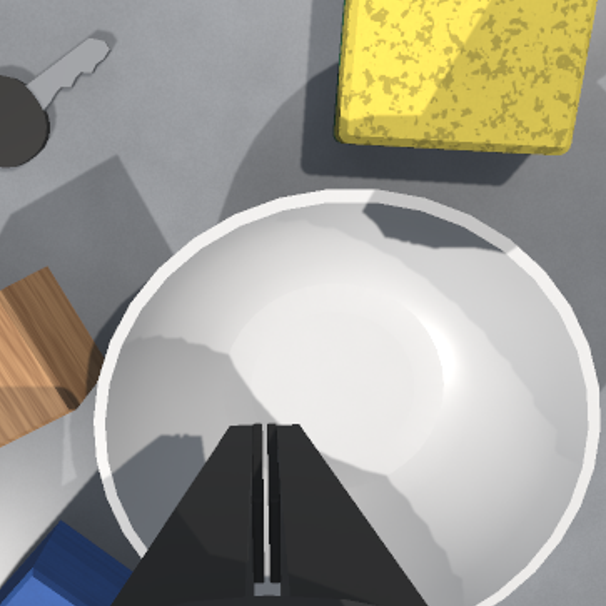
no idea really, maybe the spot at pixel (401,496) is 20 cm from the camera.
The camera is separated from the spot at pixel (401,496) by 20.8 cm.
